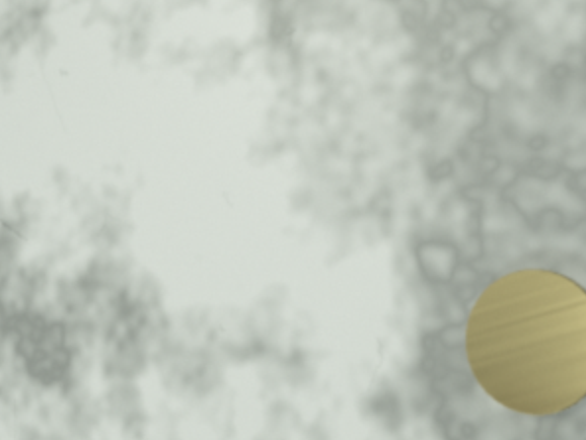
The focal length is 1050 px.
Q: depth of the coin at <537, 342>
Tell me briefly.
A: It's roughly 0.17 metres from the lens.
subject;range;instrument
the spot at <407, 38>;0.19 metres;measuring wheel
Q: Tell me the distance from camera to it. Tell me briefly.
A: 0.19 metres from the camera.
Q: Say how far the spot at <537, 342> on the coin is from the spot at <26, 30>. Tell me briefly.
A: Straight line: 0.135 metres.
